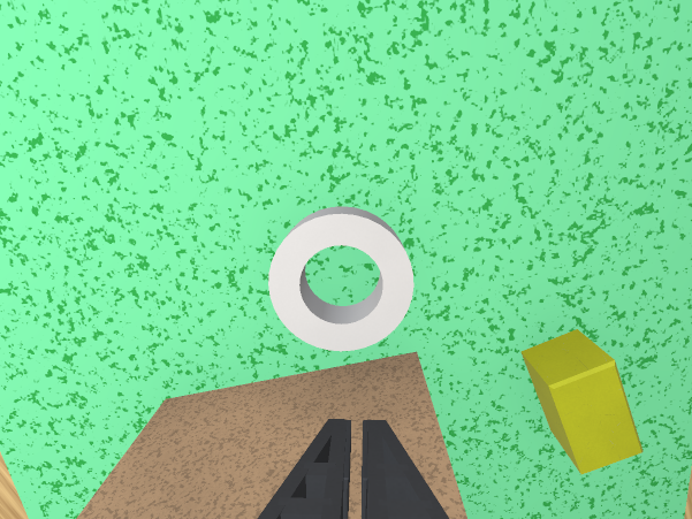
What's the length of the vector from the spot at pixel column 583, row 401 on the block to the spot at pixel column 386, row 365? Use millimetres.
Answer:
Roughly 79 mm.
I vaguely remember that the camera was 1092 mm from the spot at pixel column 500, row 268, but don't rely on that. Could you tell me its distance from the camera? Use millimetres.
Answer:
Roughly 174 mm.
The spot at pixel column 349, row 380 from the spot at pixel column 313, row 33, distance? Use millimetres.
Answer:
Roughly 137 mm.
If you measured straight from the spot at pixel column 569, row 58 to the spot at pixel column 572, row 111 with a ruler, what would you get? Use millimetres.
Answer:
Roughly 19 mm.
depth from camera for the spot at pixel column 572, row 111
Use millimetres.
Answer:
Roughly 157 mm.
